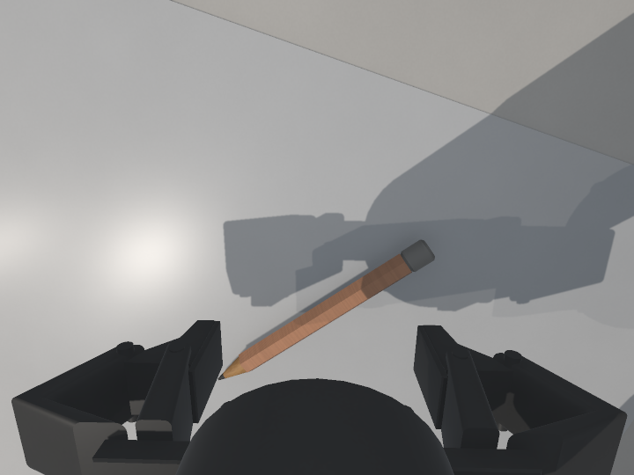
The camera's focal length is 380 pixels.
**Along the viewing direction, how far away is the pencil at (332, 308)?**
About 15cm.

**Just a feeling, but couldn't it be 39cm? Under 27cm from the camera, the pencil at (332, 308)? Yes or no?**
Yes.

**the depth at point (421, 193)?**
About 14.5cm.

